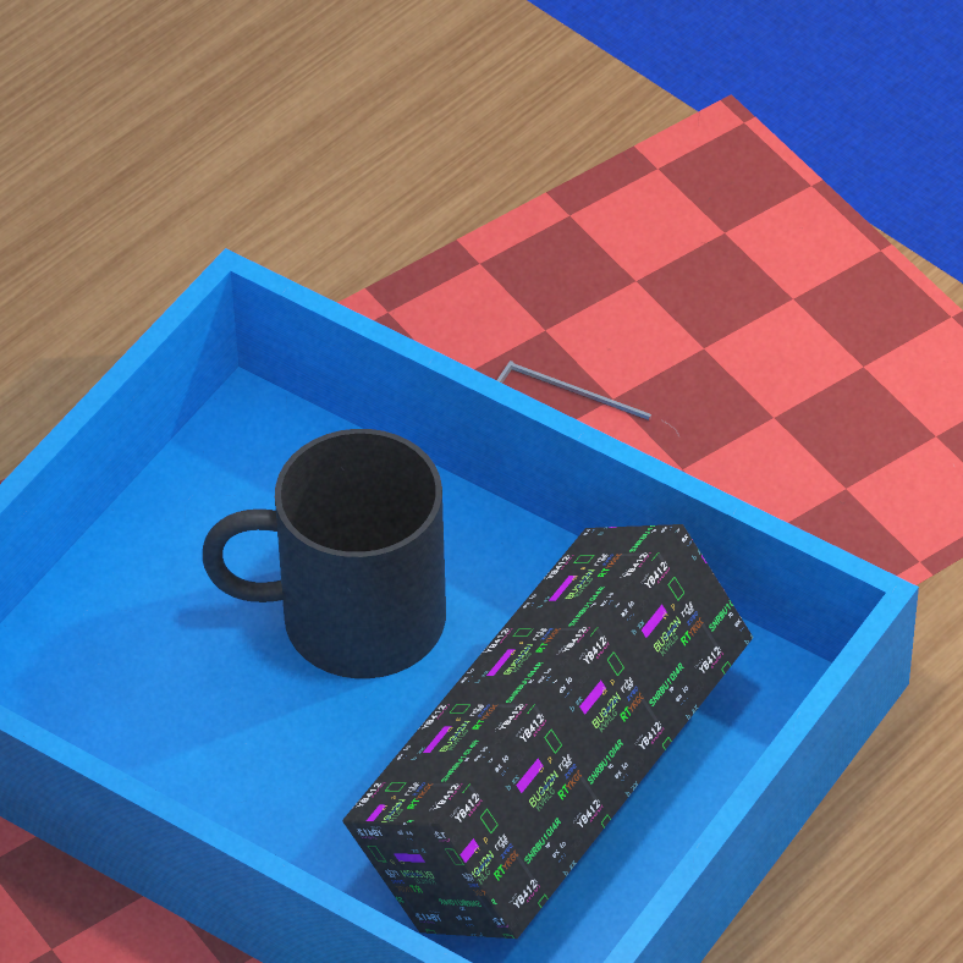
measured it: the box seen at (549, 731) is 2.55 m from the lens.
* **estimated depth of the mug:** 2.65 m
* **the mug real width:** 0.15 m
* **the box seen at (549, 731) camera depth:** 2.55 m
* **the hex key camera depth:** 2.87 m
